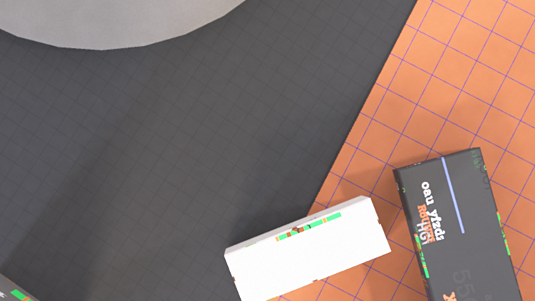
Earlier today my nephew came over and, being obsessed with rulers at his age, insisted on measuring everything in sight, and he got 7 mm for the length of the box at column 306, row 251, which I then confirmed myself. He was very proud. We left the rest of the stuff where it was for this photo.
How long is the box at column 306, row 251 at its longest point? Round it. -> It looks closer to 7 cm, so I'd double-check that 7 mm.
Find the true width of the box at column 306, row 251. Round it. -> roughly 3 cm
